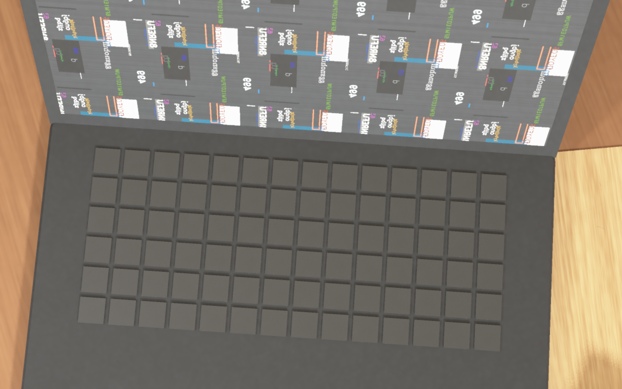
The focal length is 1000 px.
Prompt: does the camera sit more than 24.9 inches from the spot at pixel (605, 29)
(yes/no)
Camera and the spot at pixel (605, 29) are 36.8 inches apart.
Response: Yes.

